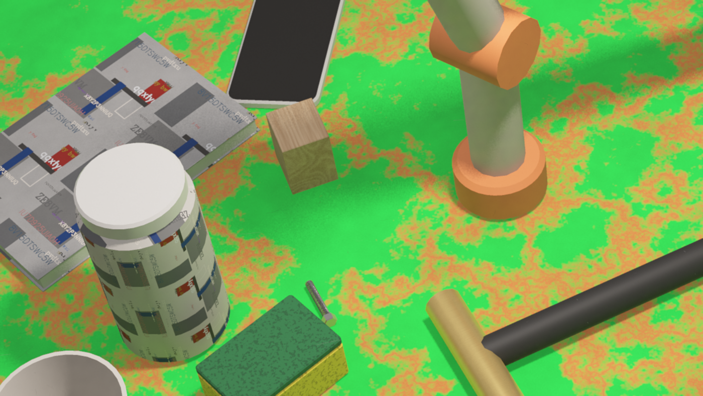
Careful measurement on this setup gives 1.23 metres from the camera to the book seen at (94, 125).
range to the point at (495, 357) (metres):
1.06
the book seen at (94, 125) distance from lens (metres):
1.23
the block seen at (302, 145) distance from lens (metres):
1.15
